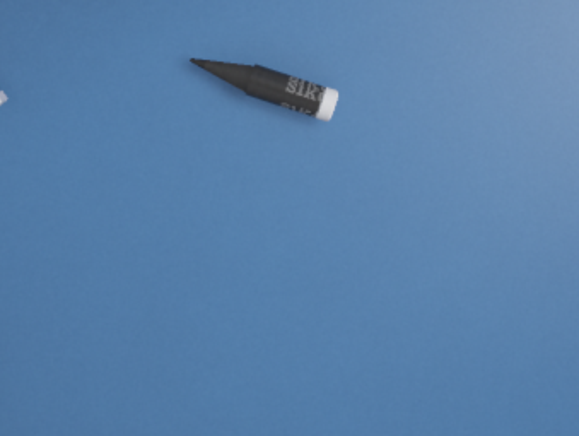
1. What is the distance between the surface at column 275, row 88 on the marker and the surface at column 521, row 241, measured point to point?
7 inches
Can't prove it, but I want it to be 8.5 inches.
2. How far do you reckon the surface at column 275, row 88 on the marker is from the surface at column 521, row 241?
7 inches
